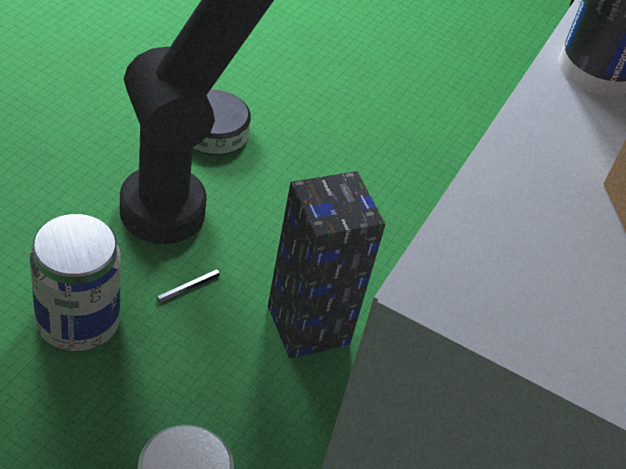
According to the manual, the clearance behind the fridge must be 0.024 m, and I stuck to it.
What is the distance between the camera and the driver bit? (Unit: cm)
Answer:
Approximately 109.4cm
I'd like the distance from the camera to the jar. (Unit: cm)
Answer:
Approximately 94.8cm
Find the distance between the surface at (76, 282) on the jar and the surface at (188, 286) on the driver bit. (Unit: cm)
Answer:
Approximately 16.8cm
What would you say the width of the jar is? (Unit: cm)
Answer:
Approximately 8cm
